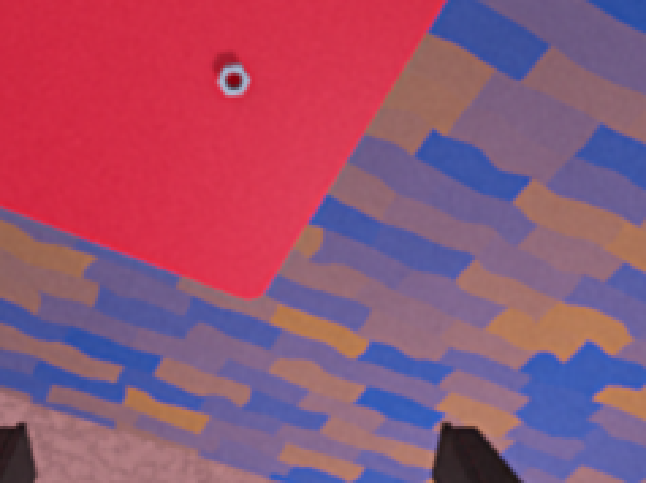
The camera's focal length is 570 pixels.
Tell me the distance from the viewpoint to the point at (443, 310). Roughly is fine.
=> 45 centimetres
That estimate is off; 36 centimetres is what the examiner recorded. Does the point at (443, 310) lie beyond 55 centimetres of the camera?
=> no
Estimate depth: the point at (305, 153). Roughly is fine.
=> 29 centimetres
